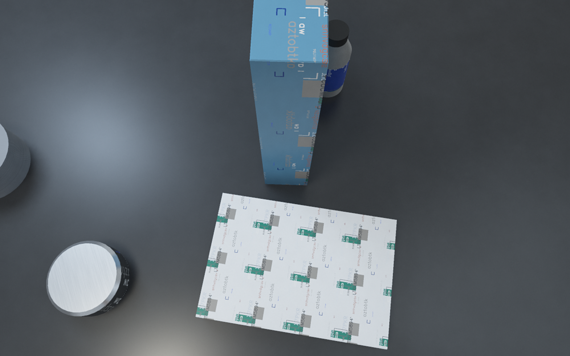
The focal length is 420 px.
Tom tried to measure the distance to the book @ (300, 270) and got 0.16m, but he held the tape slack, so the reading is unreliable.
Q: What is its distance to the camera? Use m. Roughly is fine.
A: 0.48m
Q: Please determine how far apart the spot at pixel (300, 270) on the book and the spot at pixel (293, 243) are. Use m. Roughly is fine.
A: 0.03m
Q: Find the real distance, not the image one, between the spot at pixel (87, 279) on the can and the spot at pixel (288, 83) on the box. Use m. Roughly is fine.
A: 0.33m
